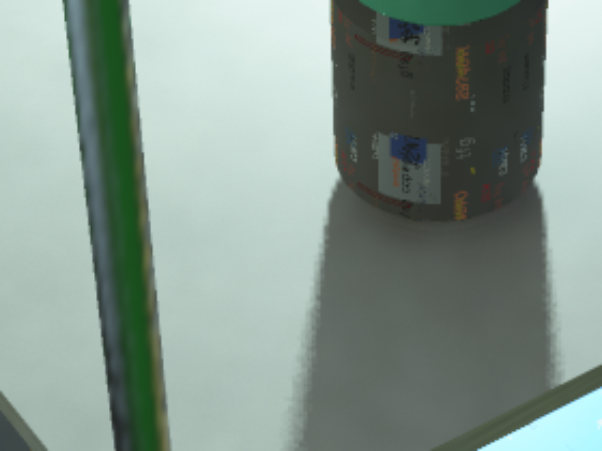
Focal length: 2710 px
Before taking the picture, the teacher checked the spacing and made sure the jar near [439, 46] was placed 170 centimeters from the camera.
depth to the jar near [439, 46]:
170 centimeters
